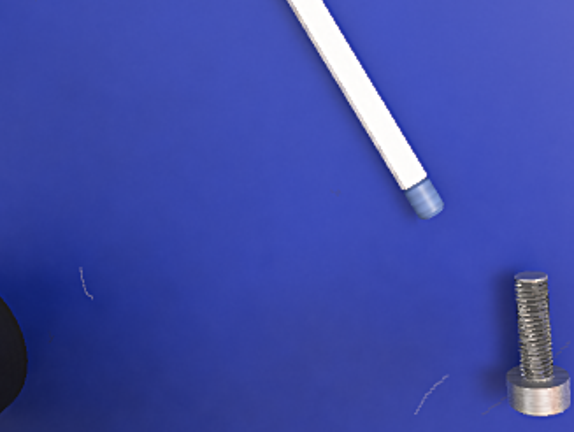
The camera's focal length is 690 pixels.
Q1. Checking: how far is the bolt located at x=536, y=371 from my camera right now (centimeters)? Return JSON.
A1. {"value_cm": 17.1}

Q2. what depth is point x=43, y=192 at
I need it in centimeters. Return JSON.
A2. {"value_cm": 21.8}

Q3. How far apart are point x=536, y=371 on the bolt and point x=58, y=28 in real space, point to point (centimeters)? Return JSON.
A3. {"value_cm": 16.1}

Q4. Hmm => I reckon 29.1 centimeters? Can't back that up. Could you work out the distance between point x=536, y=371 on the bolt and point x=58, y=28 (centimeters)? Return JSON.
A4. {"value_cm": 16.1}

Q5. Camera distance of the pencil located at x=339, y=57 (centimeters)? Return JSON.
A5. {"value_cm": 17.3}

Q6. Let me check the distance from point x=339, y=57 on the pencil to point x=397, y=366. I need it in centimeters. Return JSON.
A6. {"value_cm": 8.6}

